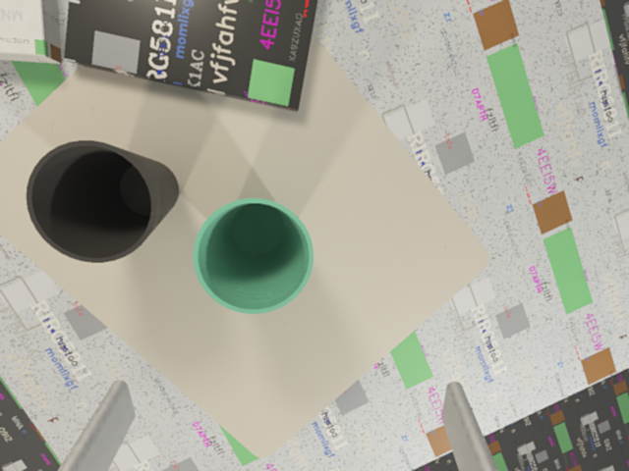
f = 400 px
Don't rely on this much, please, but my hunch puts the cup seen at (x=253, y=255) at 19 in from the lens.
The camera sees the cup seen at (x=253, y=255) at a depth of 14.1 in.
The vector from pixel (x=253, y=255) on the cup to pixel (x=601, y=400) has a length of 69.4 in.
